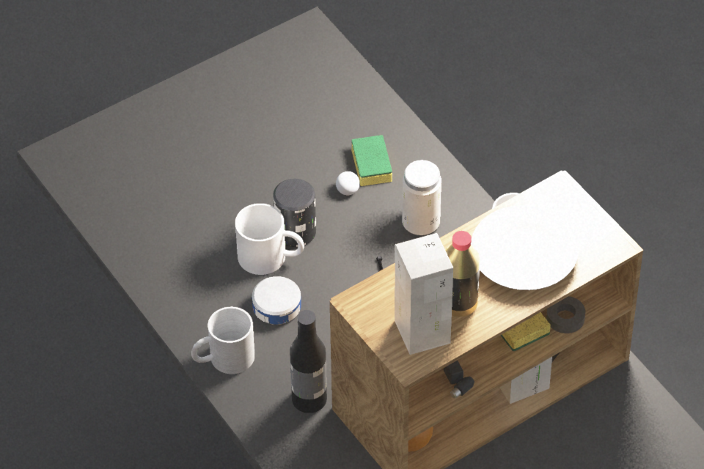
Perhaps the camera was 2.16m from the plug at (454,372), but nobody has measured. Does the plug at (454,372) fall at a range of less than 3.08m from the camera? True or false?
False
